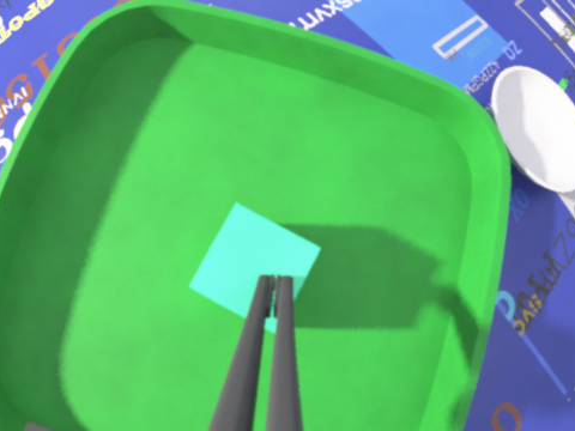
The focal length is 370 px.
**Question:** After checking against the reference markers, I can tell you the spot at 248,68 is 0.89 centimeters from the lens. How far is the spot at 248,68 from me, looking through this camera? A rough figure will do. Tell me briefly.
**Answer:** That 0.89 centimeters doesn't fit this picture. I'd estimate 22 centimeters.

